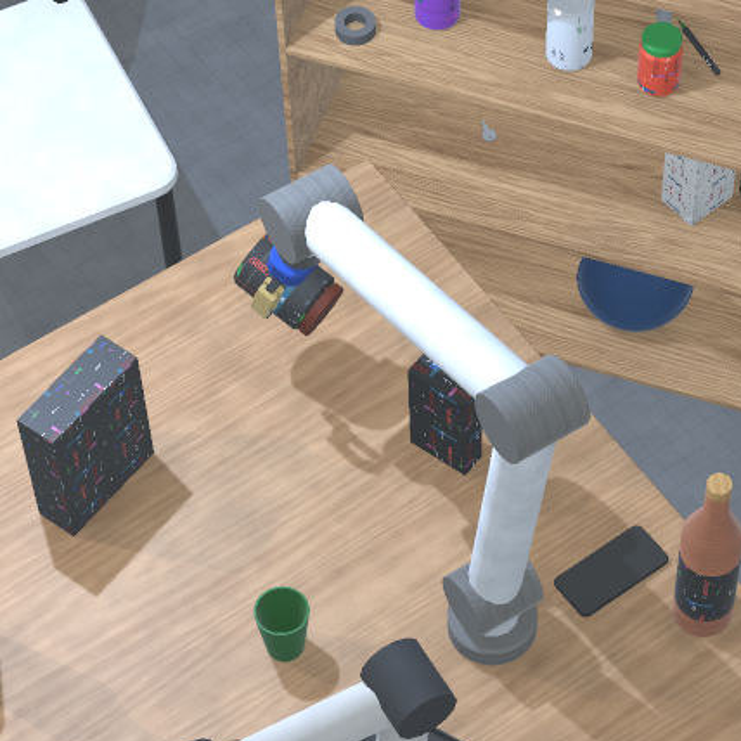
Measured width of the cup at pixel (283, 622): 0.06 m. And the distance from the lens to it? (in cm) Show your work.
True size = 6.0 cm (from the question)
Opposite edges: (257, 624), (307, 624)
Apparent size = 307 - 257 = 50 px
Focal length ≈ 2880 px
Distance from the camera = focal length · true size / apparent size = 2880 · 6.0 / 50 = 345.6 cm
